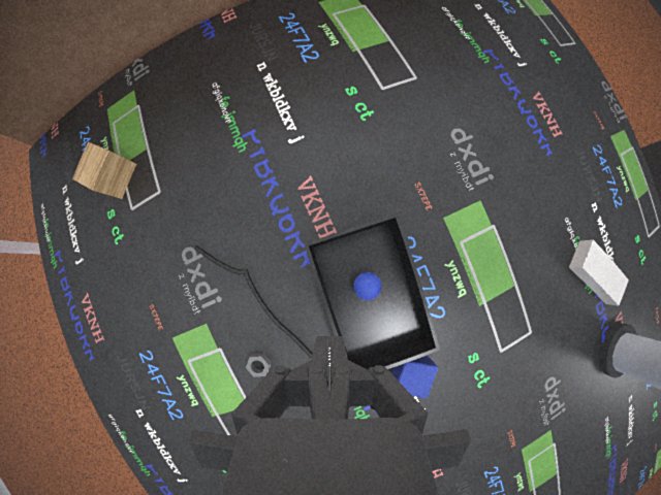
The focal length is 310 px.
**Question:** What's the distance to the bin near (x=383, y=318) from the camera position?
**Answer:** 35 centimeters.

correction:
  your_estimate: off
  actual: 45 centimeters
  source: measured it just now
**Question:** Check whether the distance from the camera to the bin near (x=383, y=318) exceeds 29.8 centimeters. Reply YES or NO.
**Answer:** YES.

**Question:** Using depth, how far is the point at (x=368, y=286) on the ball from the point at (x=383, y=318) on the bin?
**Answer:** 7.1 centimeters.

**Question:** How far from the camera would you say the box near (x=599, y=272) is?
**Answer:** 40.6 centimeters.

